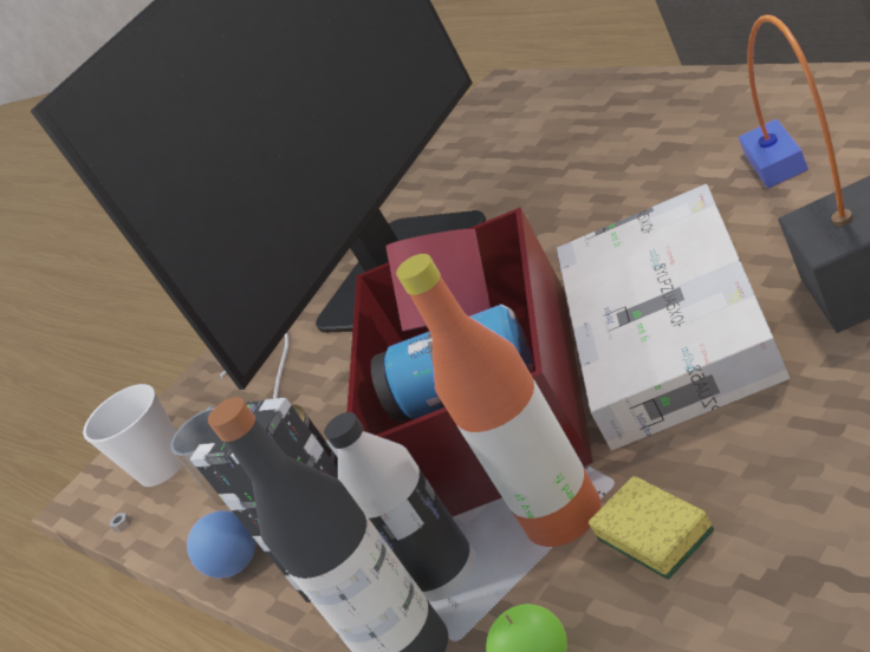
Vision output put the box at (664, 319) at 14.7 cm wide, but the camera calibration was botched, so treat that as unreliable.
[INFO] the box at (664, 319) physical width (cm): 18
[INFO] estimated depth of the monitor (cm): 144.6
